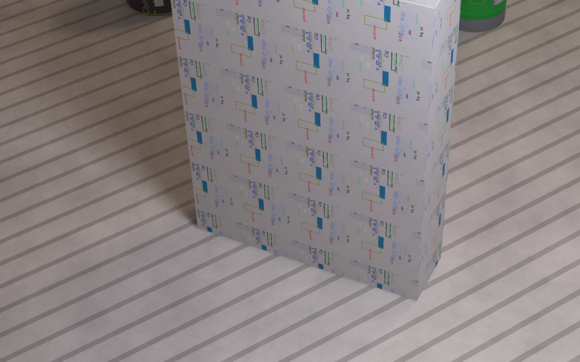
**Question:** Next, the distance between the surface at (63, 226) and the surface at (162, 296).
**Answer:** 125 millimeters

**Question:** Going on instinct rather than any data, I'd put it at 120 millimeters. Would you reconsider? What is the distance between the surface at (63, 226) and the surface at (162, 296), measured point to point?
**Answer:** 125 millimeters

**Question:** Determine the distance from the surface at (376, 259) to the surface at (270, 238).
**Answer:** 96 millimeters

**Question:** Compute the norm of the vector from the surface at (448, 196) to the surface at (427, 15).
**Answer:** 296 millimeters

